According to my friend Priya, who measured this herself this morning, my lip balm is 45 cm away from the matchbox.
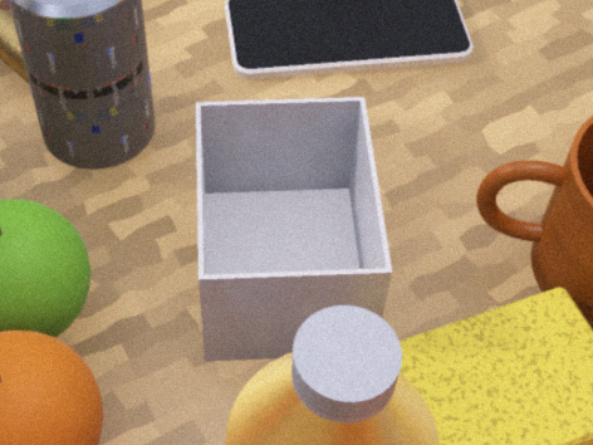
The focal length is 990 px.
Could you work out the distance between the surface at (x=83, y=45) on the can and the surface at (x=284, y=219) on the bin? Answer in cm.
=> 14.3 cm.
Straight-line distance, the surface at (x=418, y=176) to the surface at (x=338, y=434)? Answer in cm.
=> 29.9 cm.
